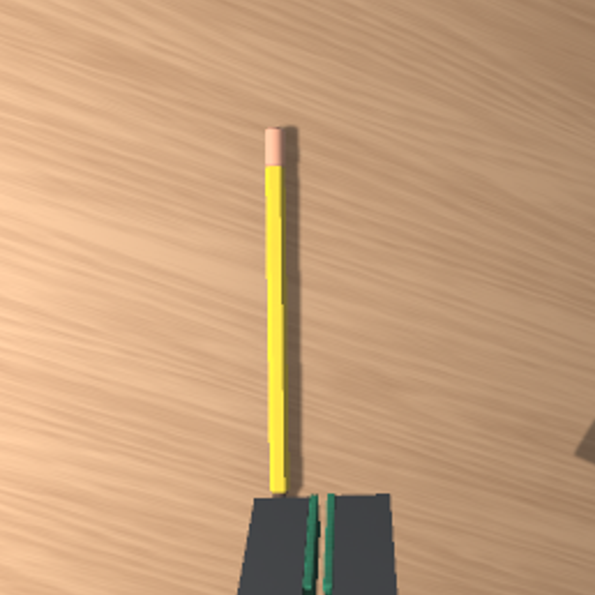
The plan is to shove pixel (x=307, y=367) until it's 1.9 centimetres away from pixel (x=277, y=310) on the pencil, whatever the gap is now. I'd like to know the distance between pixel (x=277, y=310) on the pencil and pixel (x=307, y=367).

2.7 centimetres

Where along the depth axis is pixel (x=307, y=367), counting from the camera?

25 centimetres

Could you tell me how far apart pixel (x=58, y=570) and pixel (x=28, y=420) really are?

5.8 centimetres

